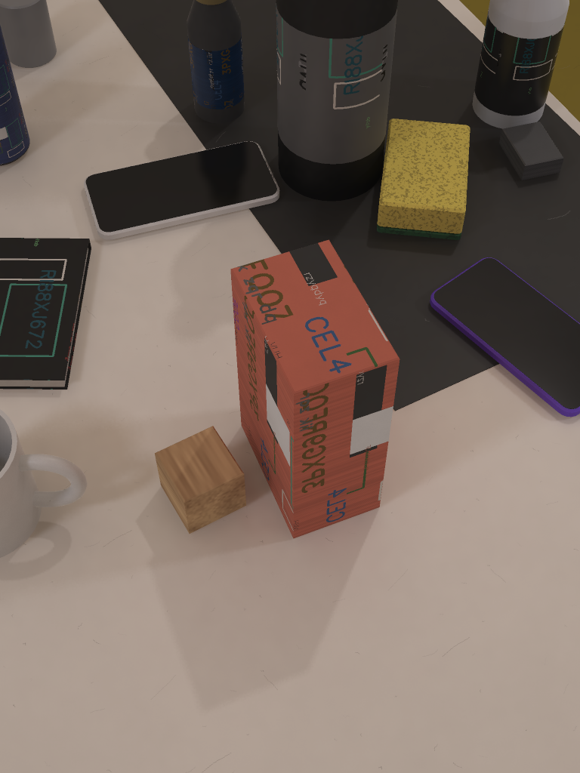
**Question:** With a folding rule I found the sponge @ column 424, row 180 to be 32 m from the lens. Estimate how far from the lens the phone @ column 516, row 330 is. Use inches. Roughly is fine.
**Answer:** 30 inches

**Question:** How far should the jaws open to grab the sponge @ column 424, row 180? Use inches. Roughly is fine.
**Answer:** 3 inches

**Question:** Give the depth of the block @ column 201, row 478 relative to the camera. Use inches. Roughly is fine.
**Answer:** 26 inches

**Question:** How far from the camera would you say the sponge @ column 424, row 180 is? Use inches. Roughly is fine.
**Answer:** 32 m can't be right. It looks like about 32 inches.

